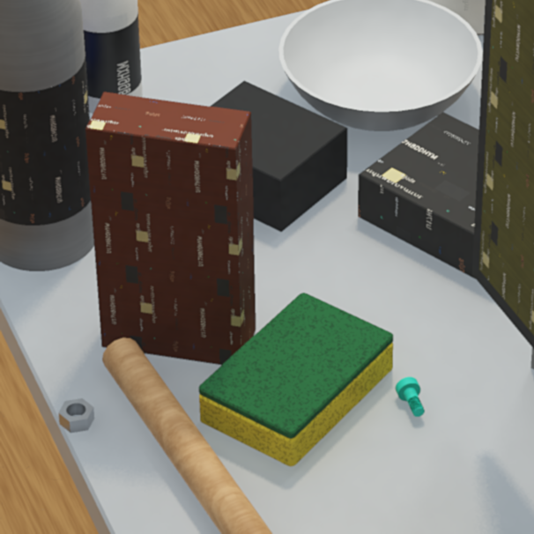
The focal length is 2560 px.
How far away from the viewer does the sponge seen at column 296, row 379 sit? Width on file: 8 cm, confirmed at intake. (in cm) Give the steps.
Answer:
Physical span = 8.0 cm (from the question)
Opposite edges: (255, 335), (339, 421)
Span in pixels = √((339 − 255)² + (421 − 335)²) = 120 px
Depth = focal length × physical span ÷ span in pixels = 2560 × 8.0 ÷ 120 = 170.7 cm
